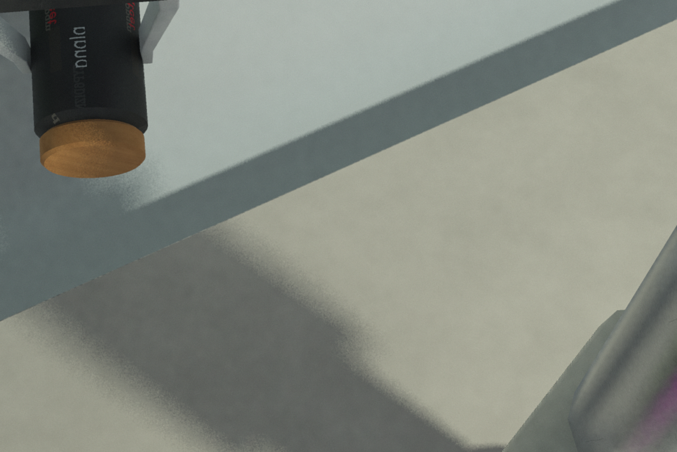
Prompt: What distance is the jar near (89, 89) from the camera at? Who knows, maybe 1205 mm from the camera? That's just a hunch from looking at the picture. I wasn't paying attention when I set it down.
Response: 623 mm.

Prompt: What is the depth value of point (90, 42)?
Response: Roughly 631 mm from the viewpoint.

